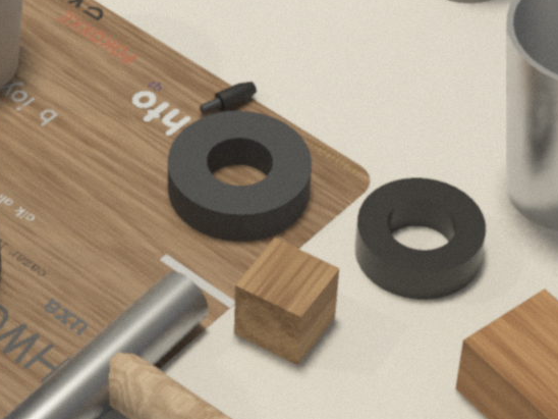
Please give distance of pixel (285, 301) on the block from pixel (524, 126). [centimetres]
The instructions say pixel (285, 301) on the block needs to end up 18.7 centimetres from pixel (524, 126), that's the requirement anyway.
14 cm

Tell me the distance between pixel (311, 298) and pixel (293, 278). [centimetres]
1.3 cm

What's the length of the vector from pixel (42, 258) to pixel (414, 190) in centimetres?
17.9 cm

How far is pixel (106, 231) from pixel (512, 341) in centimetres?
20.6 cm

